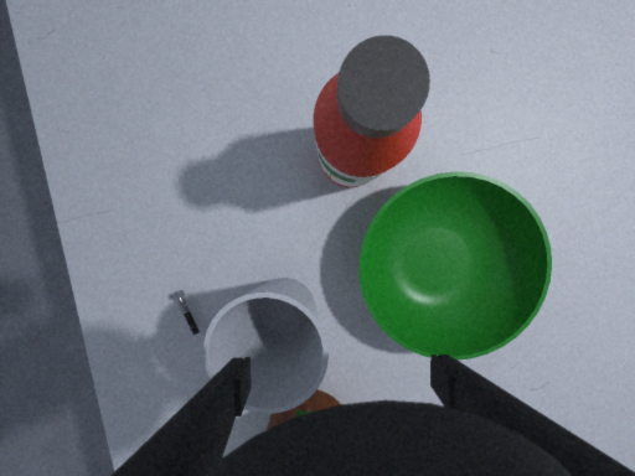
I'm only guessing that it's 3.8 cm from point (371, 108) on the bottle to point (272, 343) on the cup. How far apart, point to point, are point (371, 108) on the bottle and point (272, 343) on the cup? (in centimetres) 19.4
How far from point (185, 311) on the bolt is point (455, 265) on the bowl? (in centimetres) 21.4
